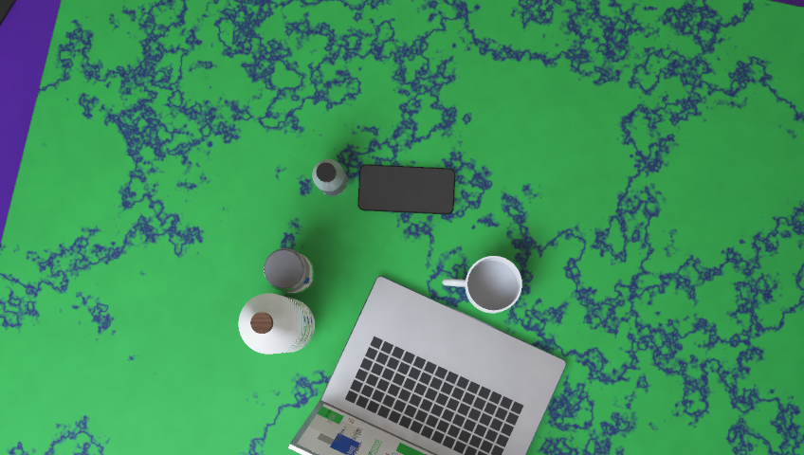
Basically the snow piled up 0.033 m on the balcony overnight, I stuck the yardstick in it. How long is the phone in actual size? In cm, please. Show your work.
Distance ≈ 220.4 cm
Edges: (358, 187), (453, 191)
Span in the image = √((453 − 358)² + (191 − 187)²) = 95 px
Focal length ≈ 1360 px
True span = distance × span in the image ÷ focal length = 220.4 × 95 ÷ 1360 = 15.4 cm
